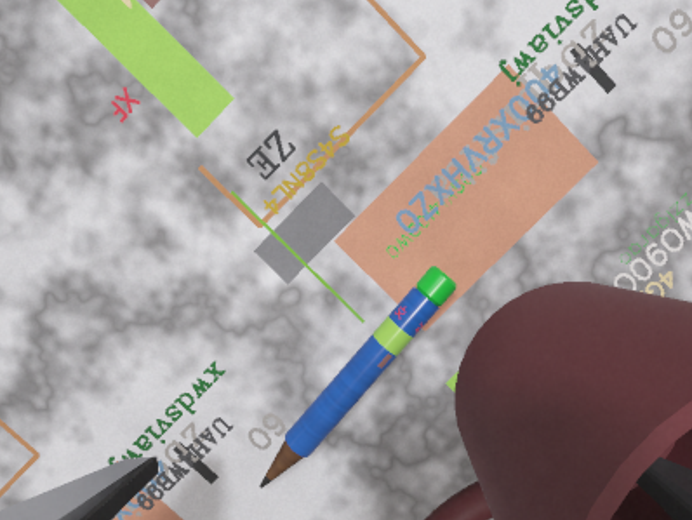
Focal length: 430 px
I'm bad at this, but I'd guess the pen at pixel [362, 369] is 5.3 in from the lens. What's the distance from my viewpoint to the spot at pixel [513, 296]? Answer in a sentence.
The distance from the camera to the spot at pixel [513, 296] is 5.1 in.
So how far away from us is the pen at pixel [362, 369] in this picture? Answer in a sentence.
The distance between the lens and the pen at pixel [362, 369] is 4.9 in.
